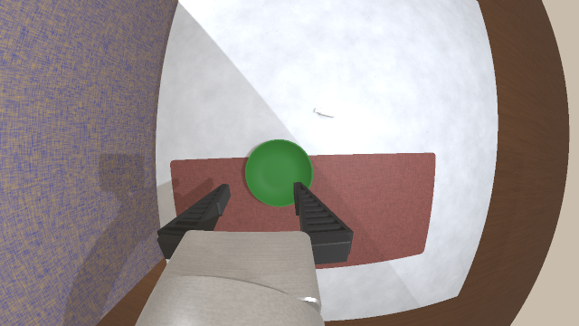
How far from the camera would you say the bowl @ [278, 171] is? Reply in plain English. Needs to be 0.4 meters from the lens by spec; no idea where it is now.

I'd say 0.447 meters.

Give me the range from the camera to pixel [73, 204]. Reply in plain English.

The camera is 0.318 meters from pixel [73, 204].

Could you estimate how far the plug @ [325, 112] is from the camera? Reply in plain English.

I'd estimate 0.427 meters.

